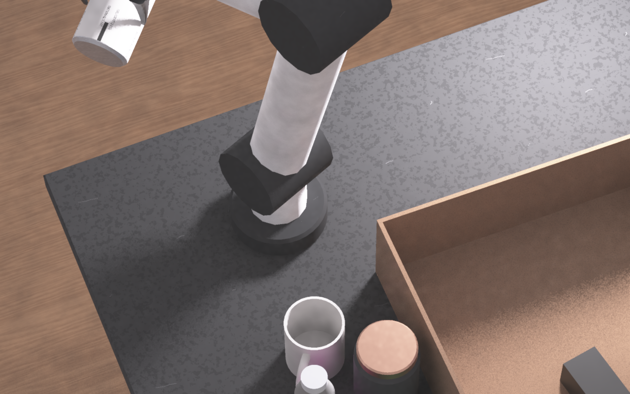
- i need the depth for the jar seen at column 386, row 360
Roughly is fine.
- I'd say 2.2 meters.
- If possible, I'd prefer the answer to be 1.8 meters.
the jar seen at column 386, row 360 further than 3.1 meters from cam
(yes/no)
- no
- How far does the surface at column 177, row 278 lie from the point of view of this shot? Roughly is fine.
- 2.4 meters, roughly.
